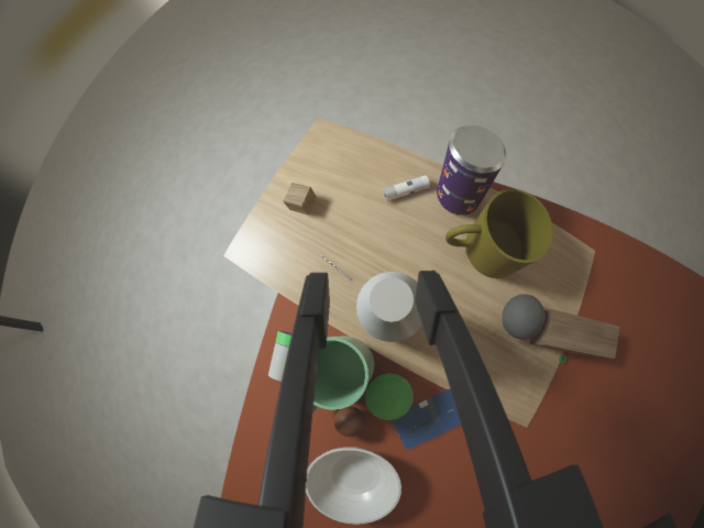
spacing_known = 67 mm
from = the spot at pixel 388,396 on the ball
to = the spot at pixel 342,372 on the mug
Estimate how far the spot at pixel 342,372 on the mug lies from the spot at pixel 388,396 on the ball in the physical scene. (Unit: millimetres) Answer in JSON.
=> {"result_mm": 67}
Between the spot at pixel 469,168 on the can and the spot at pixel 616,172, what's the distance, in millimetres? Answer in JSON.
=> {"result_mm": 1192}
